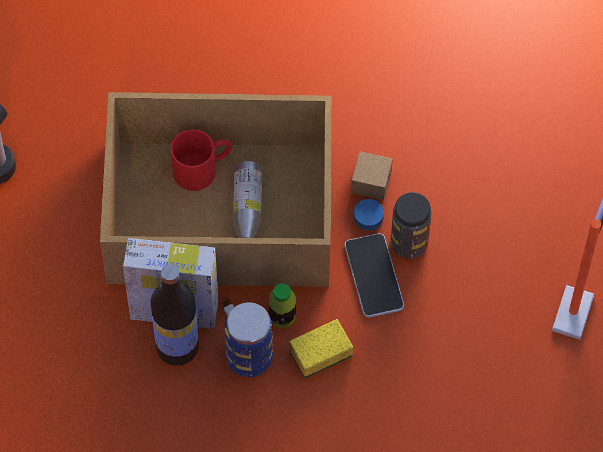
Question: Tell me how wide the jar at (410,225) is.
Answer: That'd be about 0.07 meters.

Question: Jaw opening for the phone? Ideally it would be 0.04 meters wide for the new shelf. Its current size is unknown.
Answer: About 0.08 meters across.

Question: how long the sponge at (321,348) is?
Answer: around 0.1 meters

